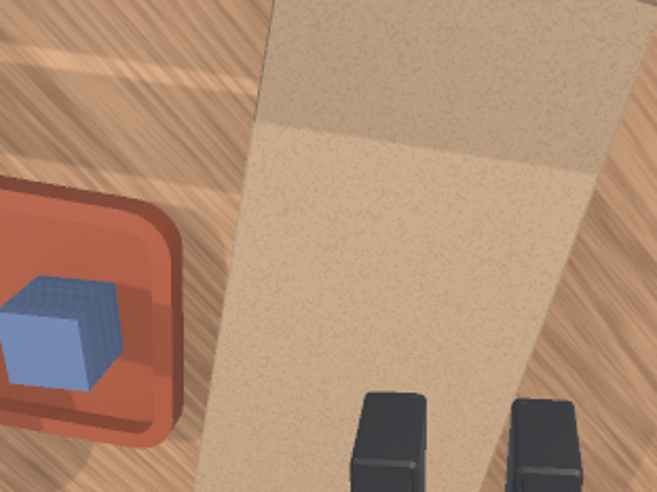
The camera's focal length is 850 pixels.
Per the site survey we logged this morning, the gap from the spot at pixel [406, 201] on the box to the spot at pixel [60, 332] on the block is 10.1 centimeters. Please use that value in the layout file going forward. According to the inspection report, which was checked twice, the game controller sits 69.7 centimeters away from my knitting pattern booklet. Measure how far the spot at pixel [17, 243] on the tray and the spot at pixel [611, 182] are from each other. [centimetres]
16.2 centimeters
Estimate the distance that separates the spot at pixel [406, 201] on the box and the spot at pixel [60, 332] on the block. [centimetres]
10.1 centimeters
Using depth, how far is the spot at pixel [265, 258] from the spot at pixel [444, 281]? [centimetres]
4.3 centimeters
